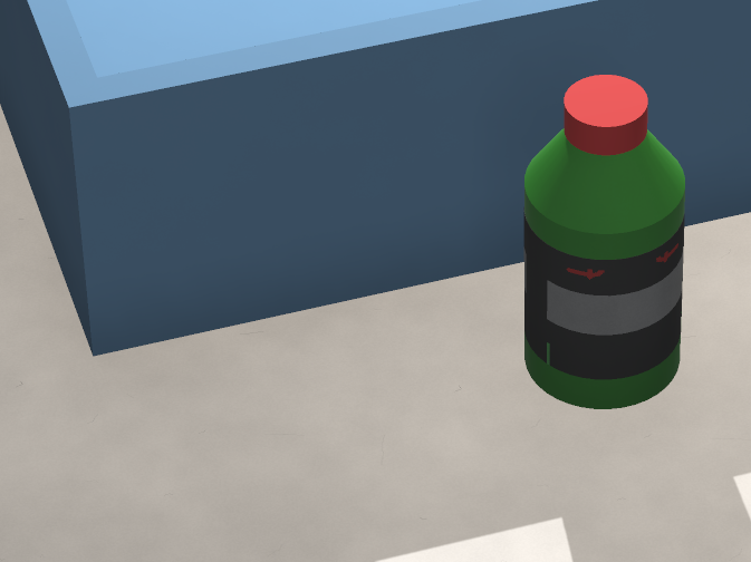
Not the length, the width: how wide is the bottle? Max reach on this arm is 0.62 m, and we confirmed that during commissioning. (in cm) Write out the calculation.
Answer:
Depth: about 142.7 cm
Opposite edges: (525, 241), (683, 241)
Size in pixels = 683 - 525 = 158 px
Focal length: about 3930 px
True size = depth * size in pixels / focal length = 142.7 * 158 / 3930 = 5.7 cm
